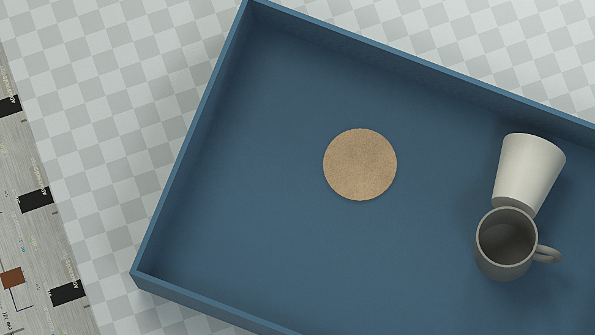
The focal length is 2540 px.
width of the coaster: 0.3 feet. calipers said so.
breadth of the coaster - 0.3 feet
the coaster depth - 10.5 feet
